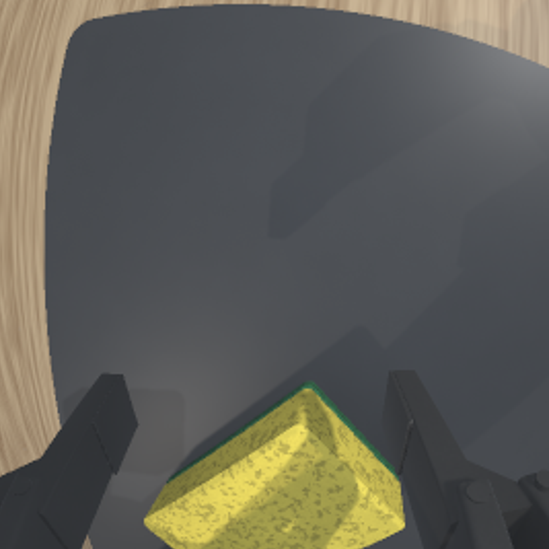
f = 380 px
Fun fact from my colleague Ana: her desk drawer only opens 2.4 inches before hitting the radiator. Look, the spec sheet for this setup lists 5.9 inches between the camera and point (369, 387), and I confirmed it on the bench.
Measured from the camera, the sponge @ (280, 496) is 5 inches away.
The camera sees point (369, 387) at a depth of 5.9 inches.
